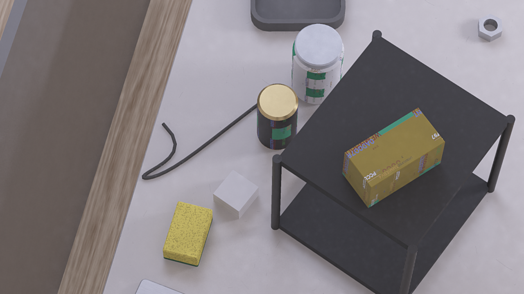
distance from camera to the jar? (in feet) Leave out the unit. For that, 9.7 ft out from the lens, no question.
9.7
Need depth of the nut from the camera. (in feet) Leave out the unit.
10.3
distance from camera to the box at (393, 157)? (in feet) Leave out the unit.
8.7
